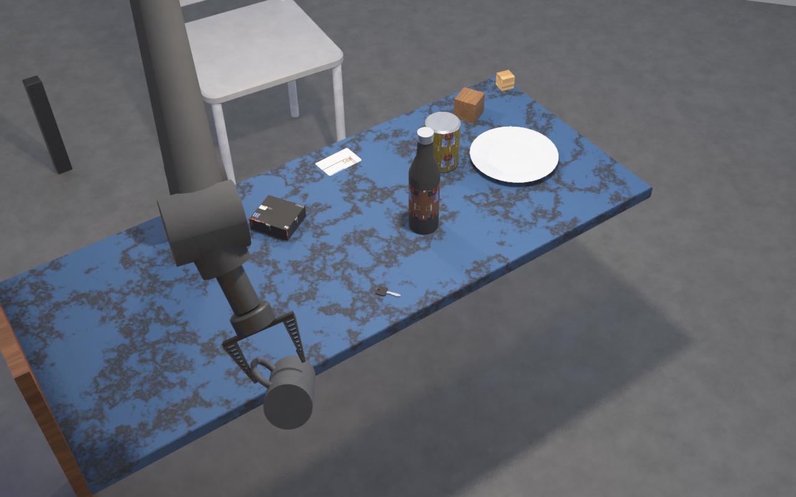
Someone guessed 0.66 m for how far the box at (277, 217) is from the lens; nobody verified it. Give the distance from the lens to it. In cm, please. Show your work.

Physical span ≈ 9.1 cm
Opposite edges: (256, 210), (299, 224)
Span in the image = √((299 - 256)² + (224 - 210)²) = 45 px
Focal length ≈ 870 px
Distance = focal length × physical span / span in the image = 870 × 9.1 / 45 = 175.9 cm
